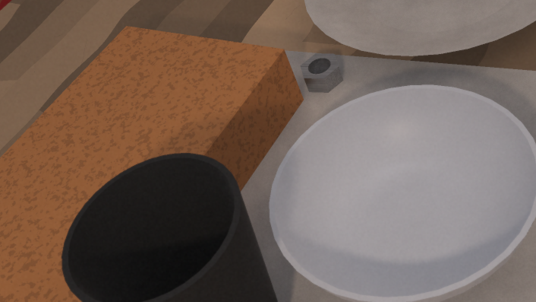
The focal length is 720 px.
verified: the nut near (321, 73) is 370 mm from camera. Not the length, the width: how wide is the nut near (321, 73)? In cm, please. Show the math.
Depth: about 37.0 cm, as given
Edges: (304, 78), (338, 67)
Size in pixels = sqrt((338 - 304)^2 + (78 - 67)^2) = 36 px
True size = depth * size in pixels / focal length = 37.0 * 36 / 720 = 1.9 cm
